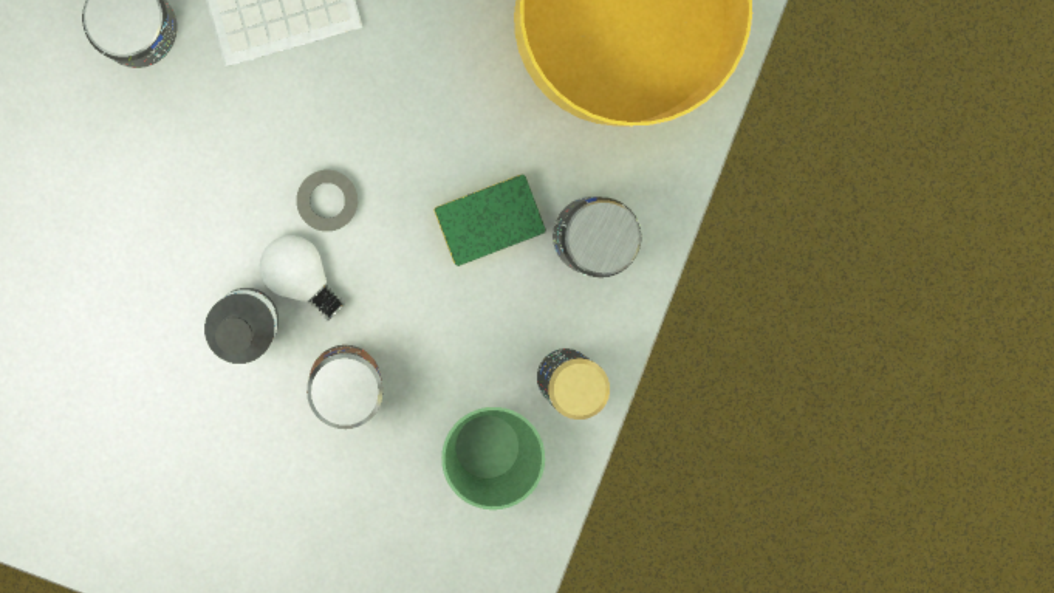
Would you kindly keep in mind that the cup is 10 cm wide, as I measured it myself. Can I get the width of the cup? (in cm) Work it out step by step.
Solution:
True span: about 10.0 cm (your figure)
No estimate is needed, so the answer is 10.0 cm.
